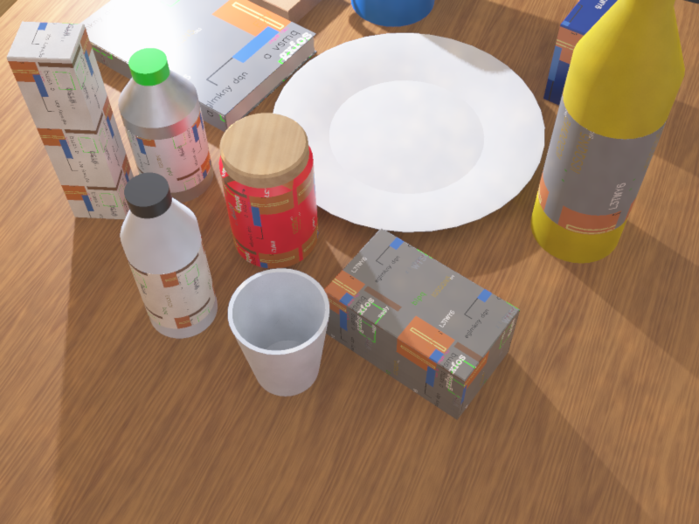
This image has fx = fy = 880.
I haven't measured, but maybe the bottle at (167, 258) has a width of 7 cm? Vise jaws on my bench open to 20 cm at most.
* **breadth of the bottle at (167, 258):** 5 cm
